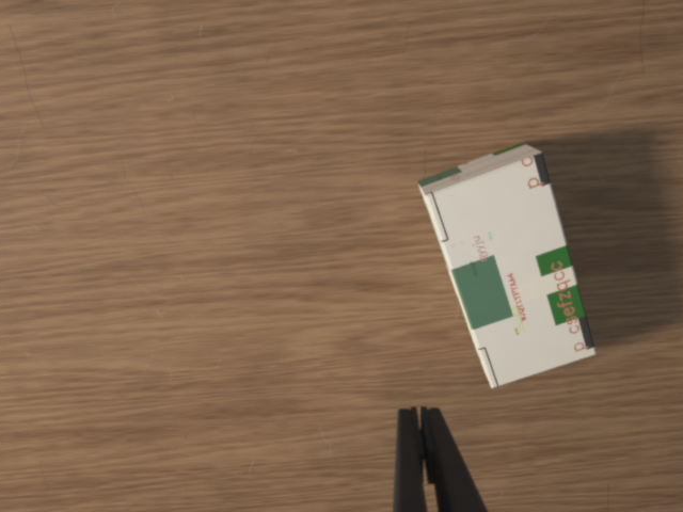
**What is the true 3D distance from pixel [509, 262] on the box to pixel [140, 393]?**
7.1 in

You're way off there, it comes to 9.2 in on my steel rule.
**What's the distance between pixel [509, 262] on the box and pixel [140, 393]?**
9.2 in

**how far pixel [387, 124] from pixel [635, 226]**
5.9 in

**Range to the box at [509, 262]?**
11 in

